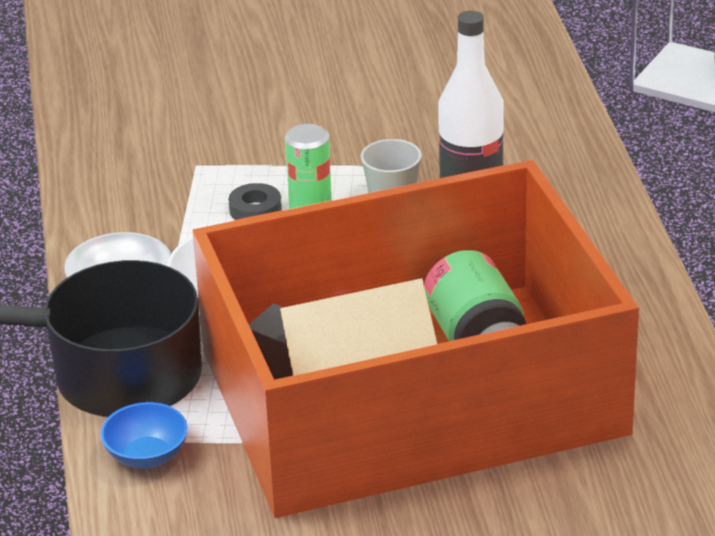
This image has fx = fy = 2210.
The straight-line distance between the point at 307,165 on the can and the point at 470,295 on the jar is 0.31 metres.
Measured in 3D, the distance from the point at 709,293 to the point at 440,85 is 1.08 metres.
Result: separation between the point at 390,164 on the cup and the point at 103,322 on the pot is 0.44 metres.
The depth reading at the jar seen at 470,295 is 2.46 metres.
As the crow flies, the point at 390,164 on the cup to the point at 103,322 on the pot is 0.44 metres.
